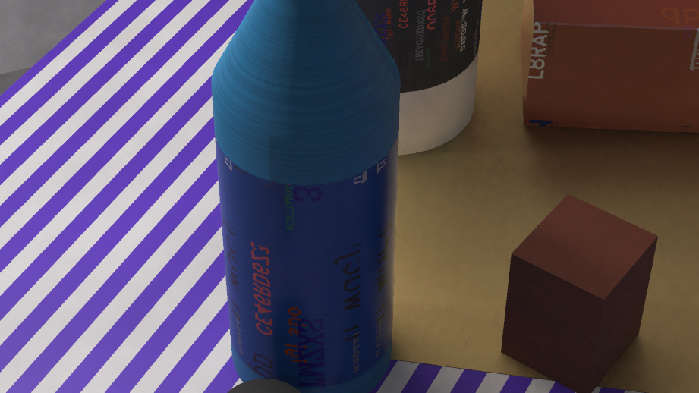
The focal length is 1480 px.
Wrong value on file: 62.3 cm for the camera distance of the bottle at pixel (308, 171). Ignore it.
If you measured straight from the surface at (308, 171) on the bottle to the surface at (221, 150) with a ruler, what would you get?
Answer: 3.9 cm
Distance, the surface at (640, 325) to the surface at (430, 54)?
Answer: 16 cm
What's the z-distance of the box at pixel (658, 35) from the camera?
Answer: 71.2 cm
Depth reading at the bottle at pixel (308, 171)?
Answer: 52.9 cm
